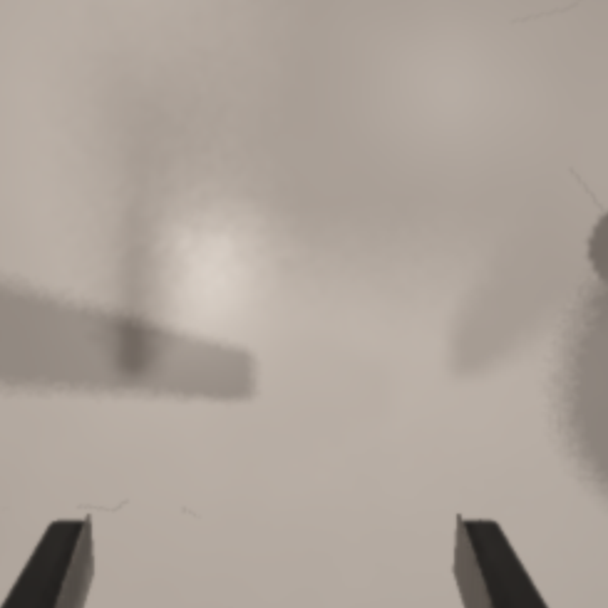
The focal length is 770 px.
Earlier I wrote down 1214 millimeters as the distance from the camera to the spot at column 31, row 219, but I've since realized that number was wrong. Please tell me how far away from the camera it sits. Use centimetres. approx. 16.8 centimeters
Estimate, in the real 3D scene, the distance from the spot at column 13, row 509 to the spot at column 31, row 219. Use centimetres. approx. 7.6 centimeters
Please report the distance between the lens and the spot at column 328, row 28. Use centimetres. approx. 15.4 centimeters
